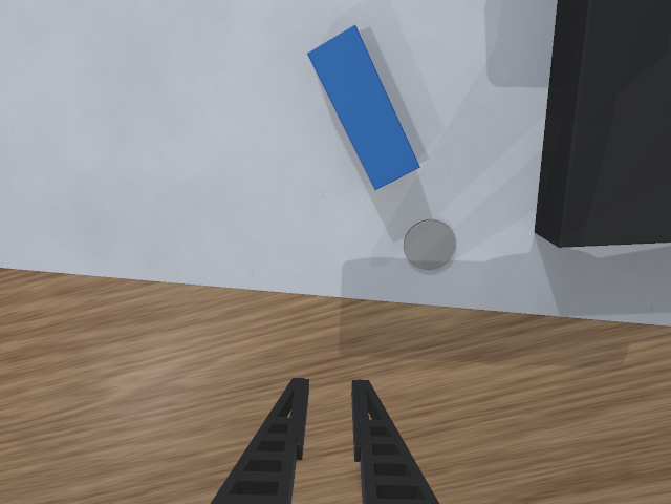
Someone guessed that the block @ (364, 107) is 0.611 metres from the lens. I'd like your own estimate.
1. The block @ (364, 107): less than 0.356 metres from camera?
Yes.
